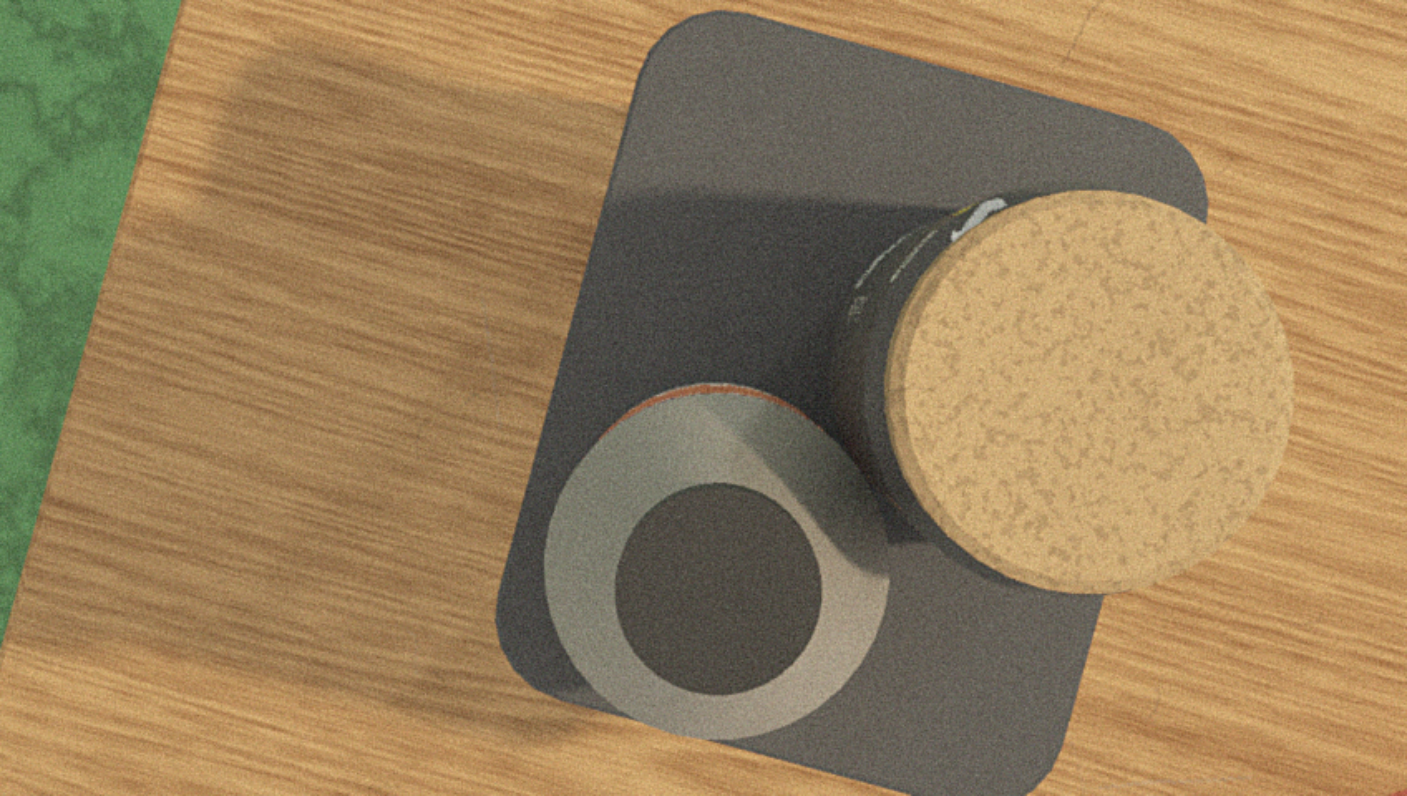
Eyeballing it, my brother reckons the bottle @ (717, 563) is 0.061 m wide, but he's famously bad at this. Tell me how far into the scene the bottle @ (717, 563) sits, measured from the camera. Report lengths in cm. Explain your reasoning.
True size ≈ 5.4 cm
Endpoints: (584, 456), (848, 676)
Size in the image = √((848 − 584)² + (676 − 456)²) = 344 px
Focal length ≈ 2670 px
Depth = focal length × true size / size in the image = 2670 × 5.4 / 344 = 41.9 cm
